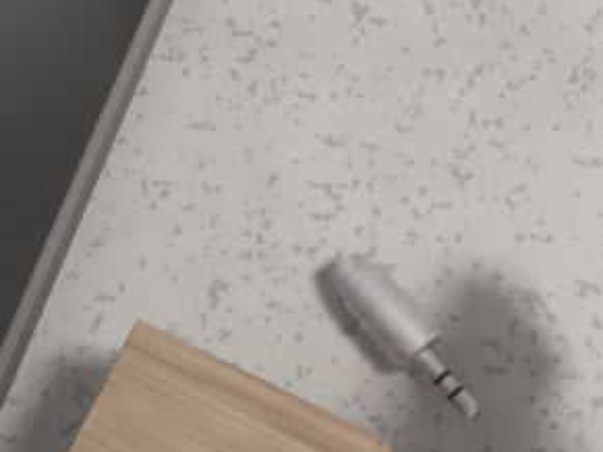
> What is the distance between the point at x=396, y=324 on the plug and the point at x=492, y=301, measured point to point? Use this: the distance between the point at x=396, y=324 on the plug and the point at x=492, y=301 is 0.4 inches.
The point at x=396, y=324 on the plug and the point at x=492, y=301 are 0.4 inches apart.
